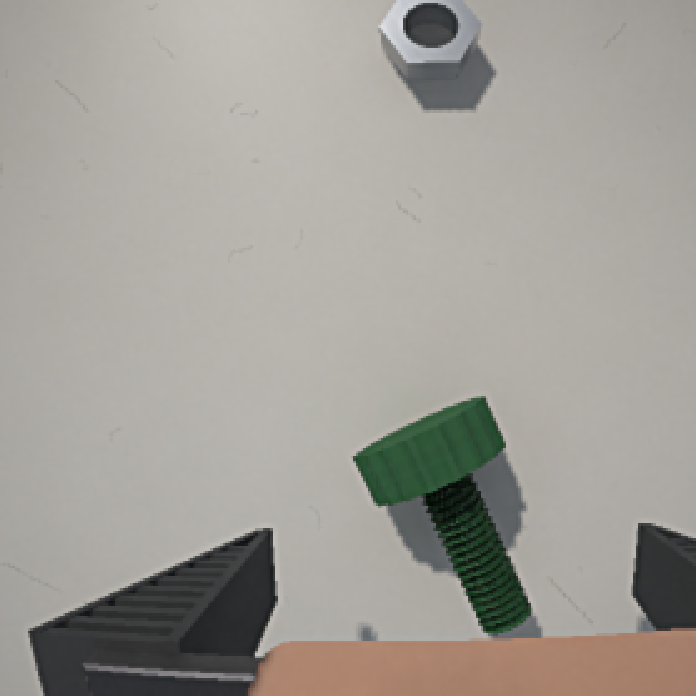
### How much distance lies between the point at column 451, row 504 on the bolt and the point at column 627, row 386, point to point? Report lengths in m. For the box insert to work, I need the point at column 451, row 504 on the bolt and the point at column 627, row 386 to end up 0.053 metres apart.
0.068

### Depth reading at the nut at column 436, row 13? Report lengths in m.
0.186

